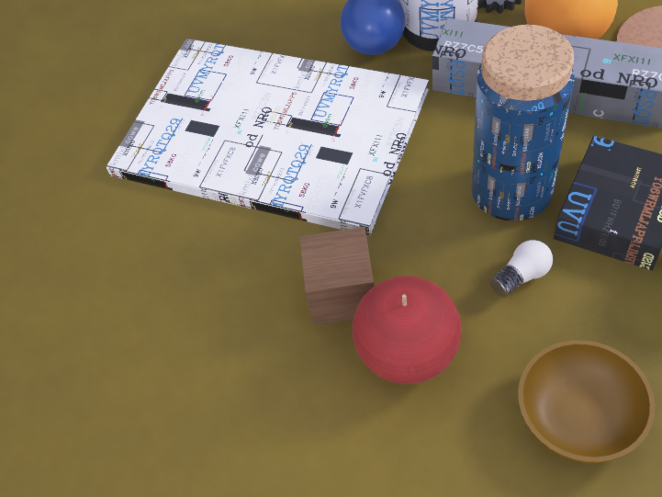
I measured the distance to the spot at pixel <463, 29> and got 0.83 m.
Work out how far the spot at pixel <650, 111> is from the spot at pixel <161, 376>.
0.508 m
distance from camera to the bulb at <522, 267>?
The camera is 0.694 m from the bulb at <522, 267>.
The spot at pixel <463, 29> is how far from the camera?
It's 0.83 m away.
